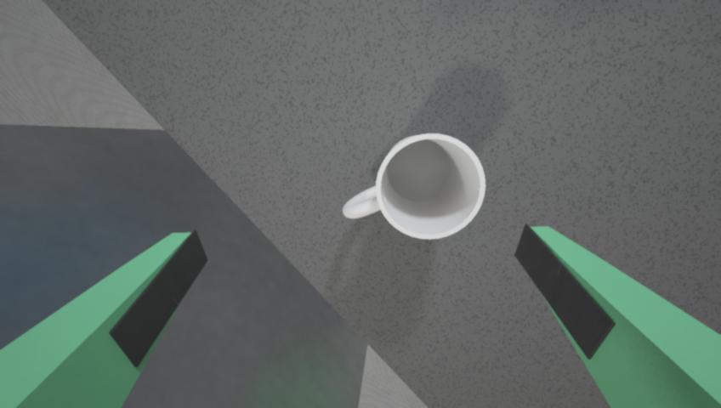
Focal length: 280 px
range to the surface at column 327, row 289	33 centimetres
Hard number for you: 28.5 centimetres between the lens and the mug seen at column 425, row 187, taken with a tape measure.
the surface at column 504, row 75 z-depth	25.7 centimetres
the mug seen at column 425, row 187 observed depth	28.5 centimetres
